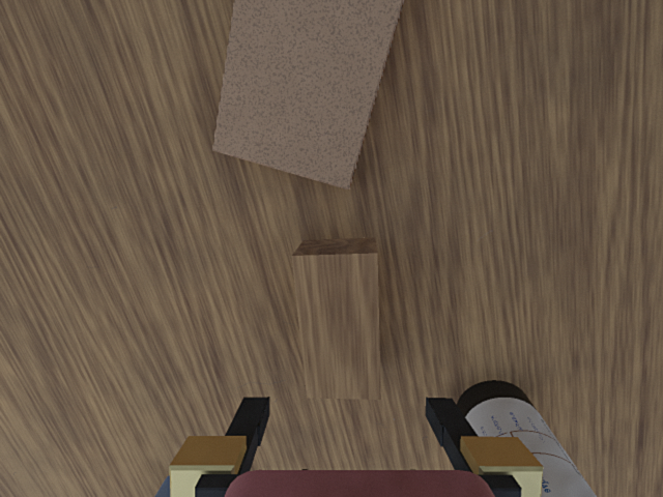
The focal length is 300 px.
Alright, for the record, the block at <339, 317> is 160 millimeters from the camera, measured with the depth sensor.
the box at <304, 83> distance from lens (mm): 138
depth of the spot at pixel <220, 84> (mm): 163
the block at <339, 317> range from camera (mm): 160
